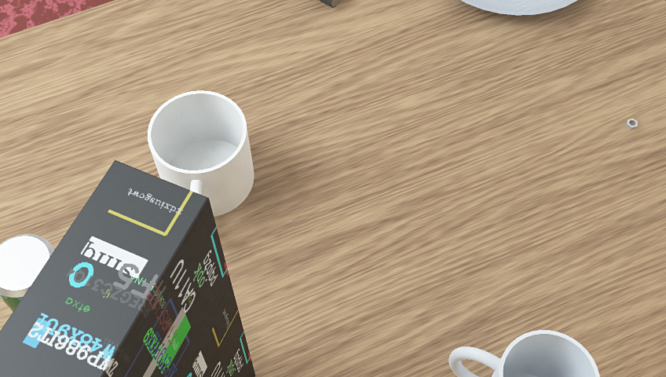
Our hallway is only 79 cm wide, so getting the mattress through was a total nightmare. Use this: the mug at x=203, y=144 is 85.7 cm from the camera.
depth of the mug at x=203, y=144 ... 85.7 cm.
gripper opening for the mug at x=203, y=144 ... 8.5 cm.
